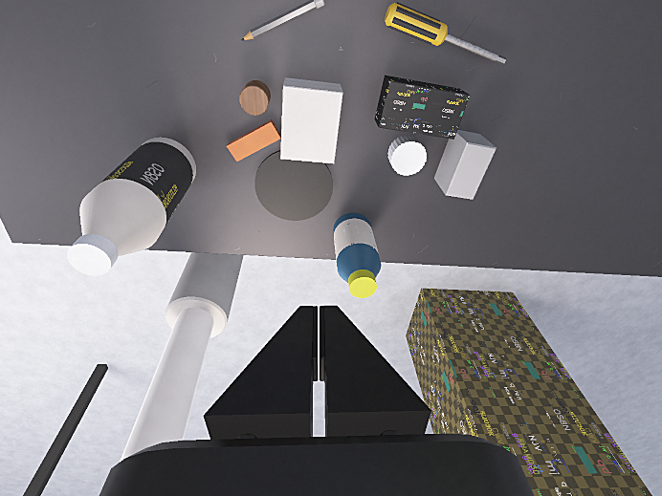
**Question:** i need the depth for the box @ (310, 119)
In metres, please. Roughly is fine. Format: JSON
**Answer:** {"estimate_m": 0.36}

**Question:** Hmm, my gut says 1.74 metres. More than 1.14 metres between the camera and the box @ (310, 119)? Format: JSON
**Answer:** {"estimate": false}

